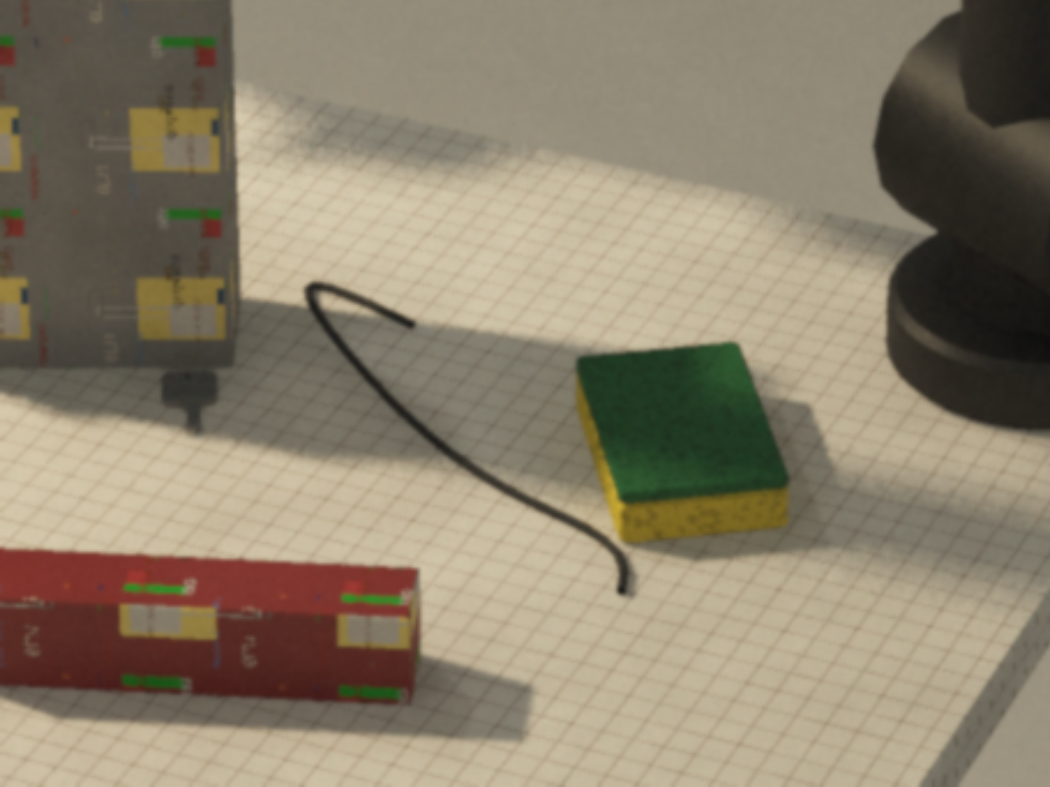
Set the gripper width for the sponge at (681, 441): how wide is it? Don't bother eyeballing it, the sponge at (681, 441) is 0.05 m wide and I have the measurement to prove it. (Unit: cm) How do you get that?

Actual span ≈ 5.0 cm, as given
So the width is 5.0 cm.
